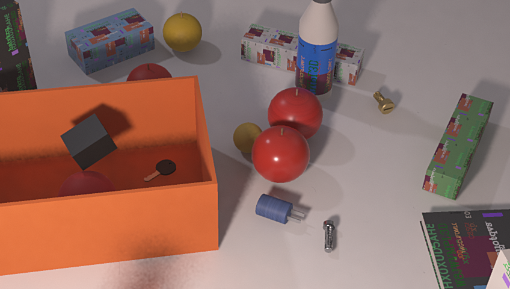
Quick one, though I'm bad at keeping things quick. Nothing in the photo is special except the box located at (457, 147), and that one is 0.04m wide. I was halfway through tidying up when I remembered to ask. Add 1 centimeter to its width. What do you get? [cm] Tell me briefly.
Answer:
That would be 5 centimeters.
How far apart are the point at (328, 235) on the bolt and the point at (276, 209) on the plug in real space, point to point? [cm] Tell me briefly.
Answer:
Straight line: 6.2 centimeters.
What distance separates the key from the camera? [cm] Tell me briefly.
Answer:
The depth is 90.4 centimeters.
